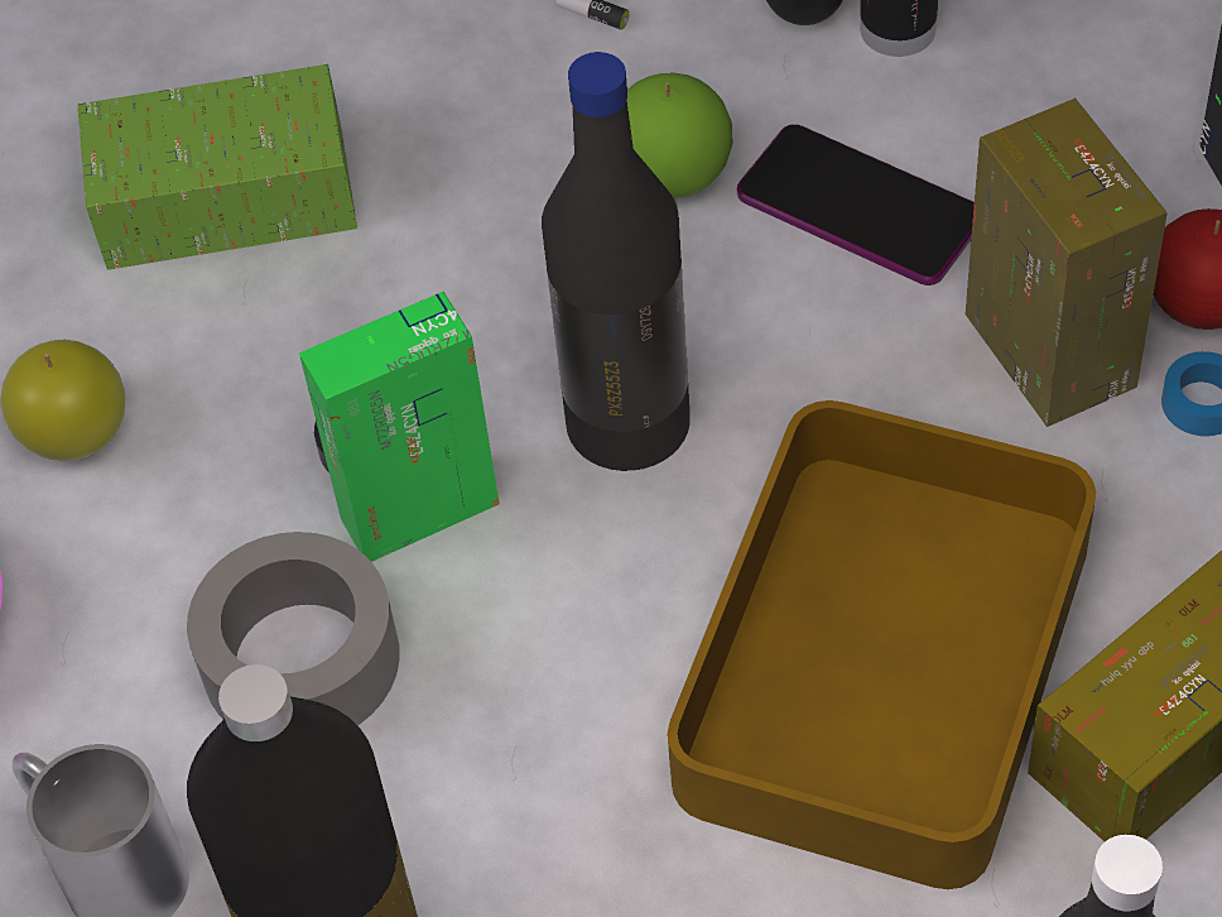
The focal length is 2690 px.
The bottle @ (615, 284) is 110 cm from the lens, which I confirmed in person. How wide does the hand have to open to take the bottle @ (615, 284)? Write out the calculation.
Distance ≈ 110.0 cm (given)
Endpoints: (546, 265), (681, 257)
Size in the image = sqrt((681 - 546)^2 + (265 - 257)^2) = 135 px
Actual size = distance * size in the image / focal length = 110.0 * 135 / 2690 = 5.5 cm
